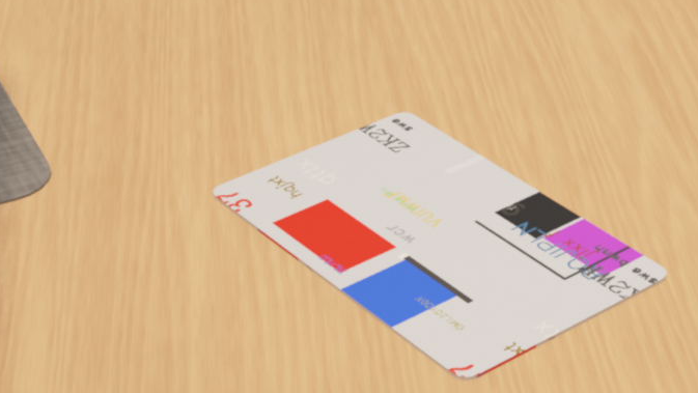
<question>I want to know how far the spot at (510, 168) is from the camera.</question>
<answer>Approximately 40.1 cm</answer>
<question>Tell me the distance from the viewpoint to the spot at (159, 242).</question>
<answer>Approximately 38.2 cm</answer>
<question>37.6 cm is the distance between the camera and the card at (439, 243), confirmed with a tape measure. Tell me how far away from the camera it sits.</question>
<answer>37.6 cm</answer>
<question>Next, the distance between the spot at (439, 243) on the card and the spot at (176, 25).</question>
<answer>Approximately 12 cm</answer>
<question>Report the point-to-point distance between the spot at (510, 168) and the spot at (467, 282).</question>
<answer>Approximately 4.6 cm</answer>
